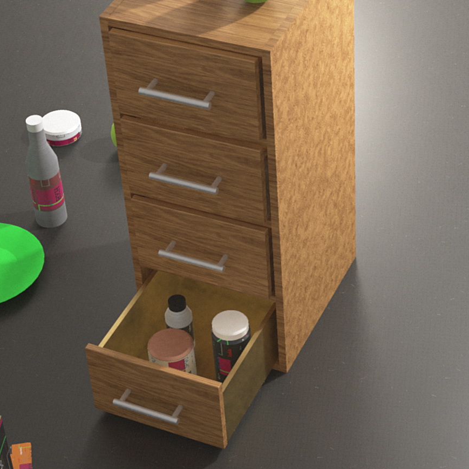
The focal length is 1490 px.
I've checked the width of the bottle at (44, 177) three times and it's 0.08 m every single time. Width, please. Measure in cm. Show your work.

Physical span ≈ 8.0 cm (from the question)
There's nothing to calculate: the width is 8.0 cm.
